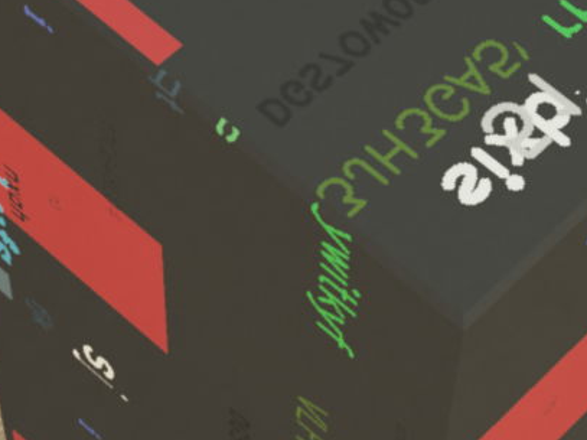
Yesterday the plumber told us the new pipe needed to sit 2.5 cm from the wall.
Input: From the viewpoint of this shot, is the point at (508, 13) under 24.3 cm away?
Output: yes
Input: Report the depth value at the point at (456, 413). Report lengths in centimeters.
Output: 20.7 cm
